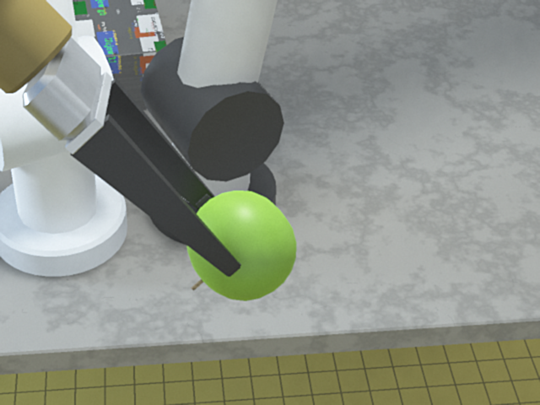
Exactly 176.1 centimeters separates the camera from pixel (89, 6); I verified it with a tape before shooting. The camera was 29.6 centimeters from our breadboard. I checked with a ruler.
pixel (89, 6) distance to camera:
176.1 centimeters
